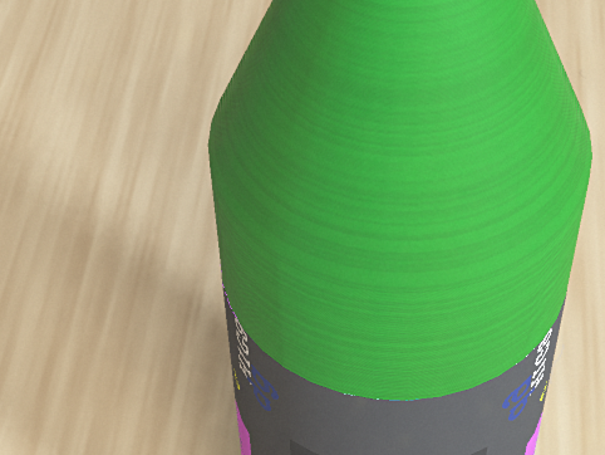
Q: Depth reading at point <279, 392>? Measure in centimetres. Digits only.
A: 28.6
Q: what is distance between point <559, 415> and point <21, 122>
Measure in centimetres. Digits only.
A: 24
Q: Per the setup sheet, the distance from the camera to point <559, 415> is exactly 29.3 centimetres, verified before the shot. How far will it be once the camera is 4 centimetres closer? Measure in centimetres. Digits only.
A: 25.3
